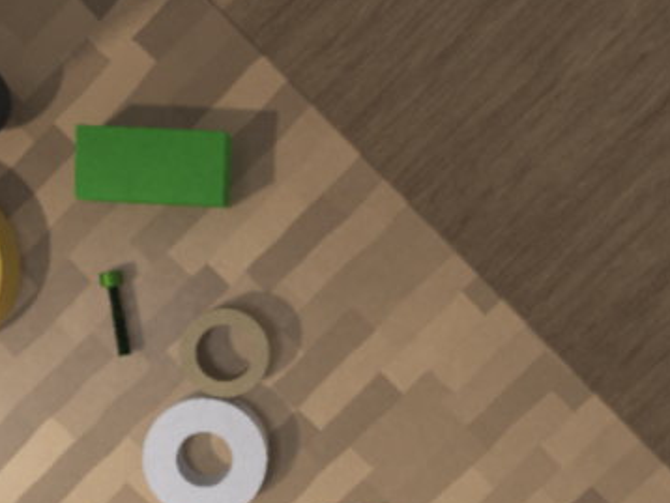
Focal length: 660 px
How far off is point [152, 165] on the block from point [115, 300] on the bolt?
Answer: I'd say 3.1 inches.
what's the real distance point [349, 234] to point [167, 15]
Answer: roughly 6.2 inches
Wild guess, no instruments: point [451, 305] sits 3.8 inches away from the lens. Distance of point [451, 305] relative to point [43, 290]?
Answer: Around 9.3 inches.
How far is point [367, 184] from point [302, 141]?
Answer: ~1.7 inches
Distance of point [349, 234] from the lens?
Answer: Around 14.9 inches.
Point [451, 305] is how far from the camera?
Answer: Depth: 15.1 inches.
